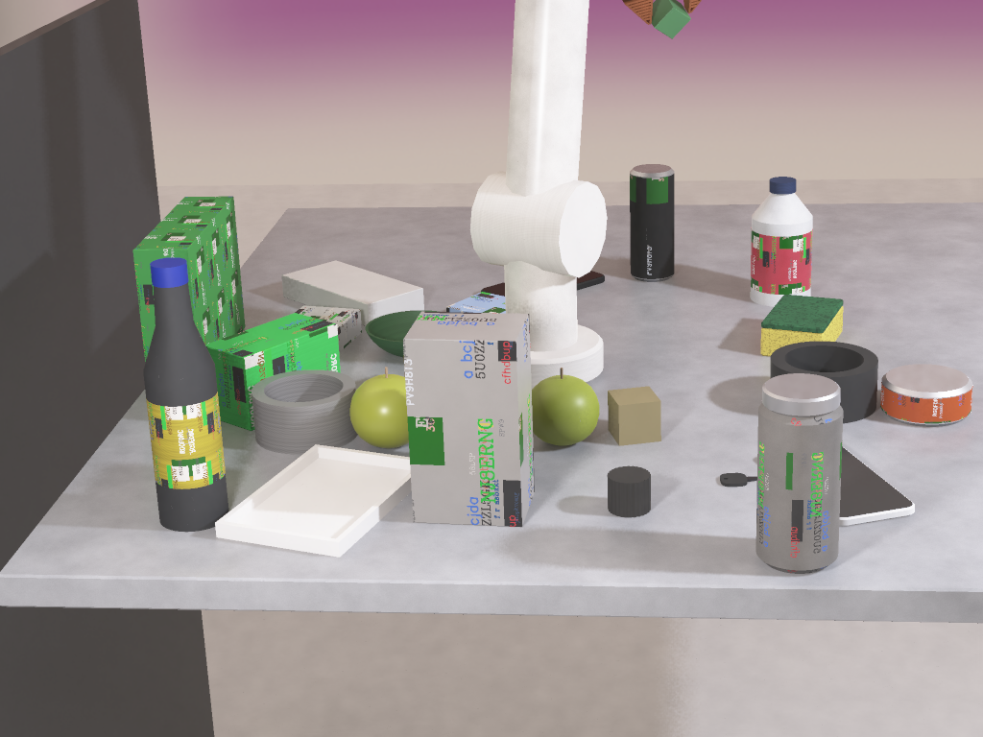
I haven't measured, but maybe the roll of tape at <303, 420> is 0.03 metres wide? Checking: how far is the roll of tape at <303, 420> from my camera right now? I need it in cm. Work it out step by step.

Actual span ≈ 9.2 cm
Edge pixels: (253, 416), (350, 407)
Apparent span = √((350 − 253)² + (416 − 407)²) = 97 px
Focal length ≈ 1770 px
Distance = focal length × actual span / apparent span = 1770 × 9.2 / 97 = 167.9 cm
